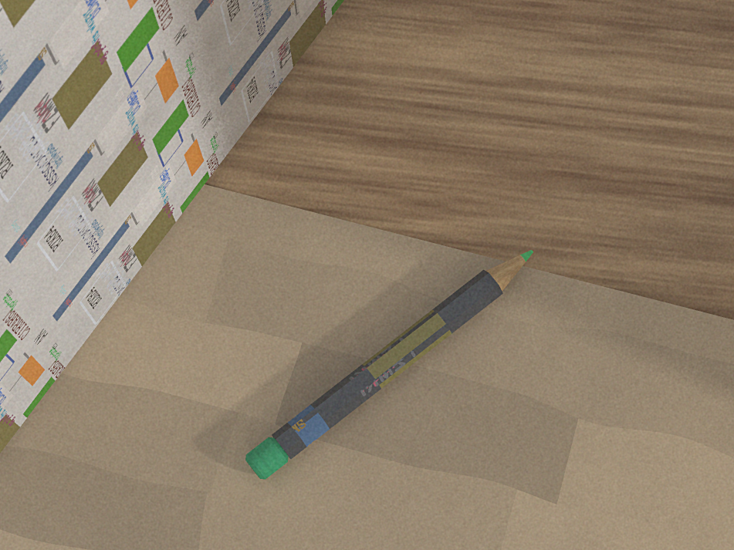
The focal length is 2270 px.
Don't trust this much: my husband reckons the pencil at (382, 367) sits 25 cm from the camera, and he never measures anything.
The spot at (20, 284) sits 51.4 cm from the camera.
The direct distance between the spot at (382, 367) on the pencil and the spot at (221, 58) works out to 9.8 cm.
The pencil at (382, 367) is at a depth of 59.3 cm.
